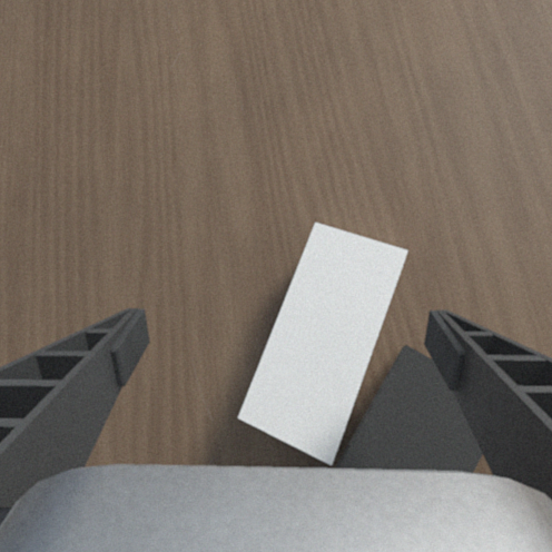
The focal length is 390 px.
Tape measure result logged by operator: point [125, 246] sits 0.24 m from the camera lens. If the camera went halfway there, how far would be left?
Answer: 0.12 m
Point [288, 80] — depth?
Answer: ~0.239 m
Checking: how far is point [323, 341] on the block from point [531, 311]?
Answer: ~0.098 m
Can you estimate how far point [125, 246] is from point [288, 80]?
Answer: ~0.145 m
